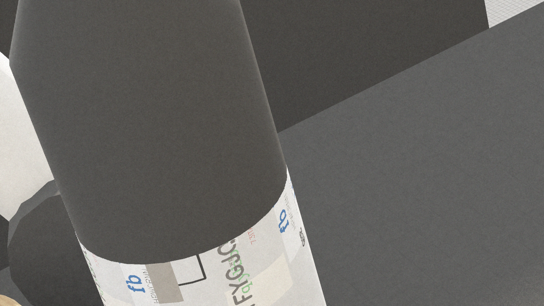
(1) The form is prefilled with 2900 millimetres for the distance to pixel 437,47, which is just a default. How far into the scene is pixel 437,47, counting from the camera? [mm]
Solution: 1343
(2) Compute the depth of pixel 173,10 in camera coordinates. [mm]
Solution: 468
